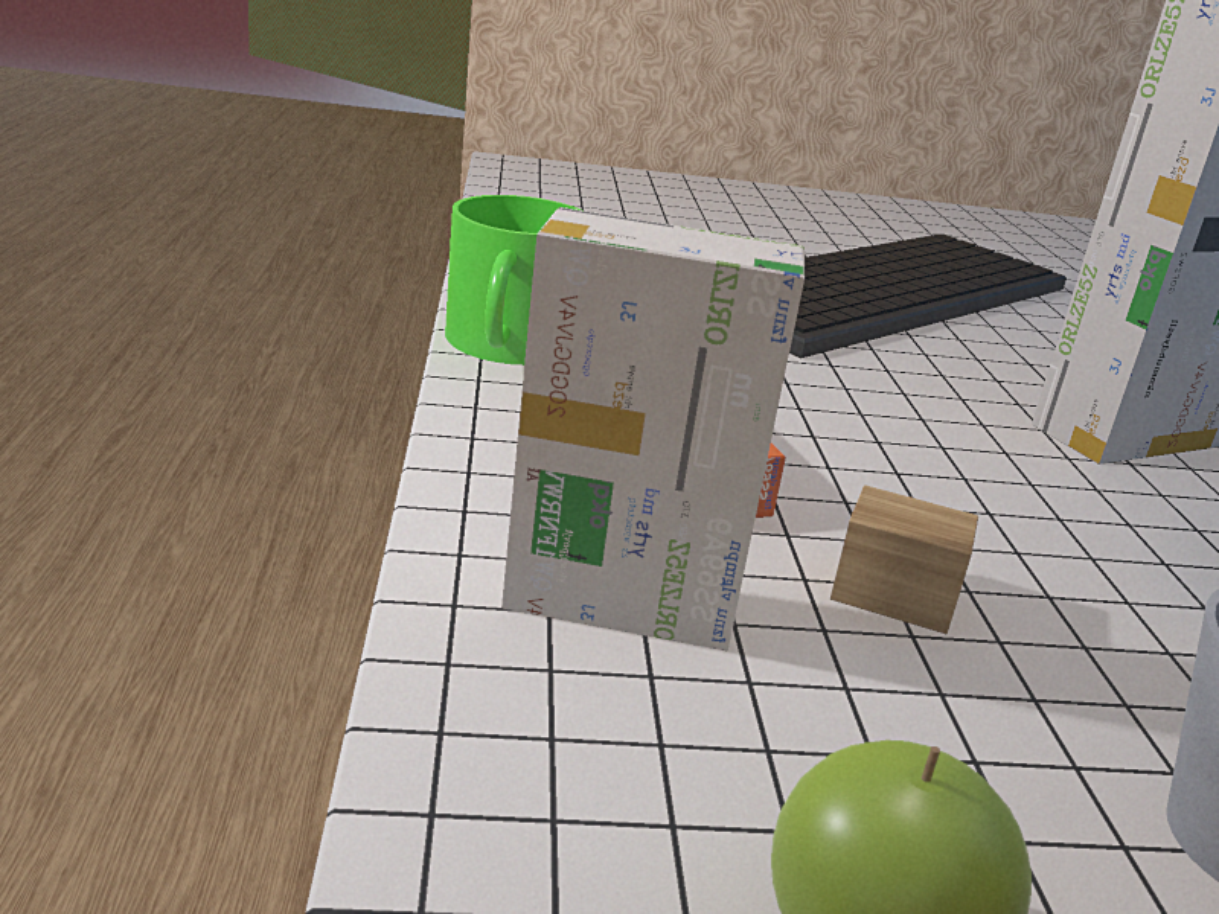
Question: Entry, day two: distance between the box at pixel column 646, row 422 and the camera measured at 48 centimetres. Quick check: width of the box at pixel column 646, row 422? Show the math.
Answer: Distance from the camera ≈ 48.0 cm (given)
Opposite edges: (522, 408), (768, 449)
Apparent size = sqrt((768 - 522)^2 + (449 - 408)^2) = 249 px
Focal length ≈ 1140 px
Physical size = distance from the camera * apparent size / focal length = 48.0 * 249 / 1140 = 10.5 cm
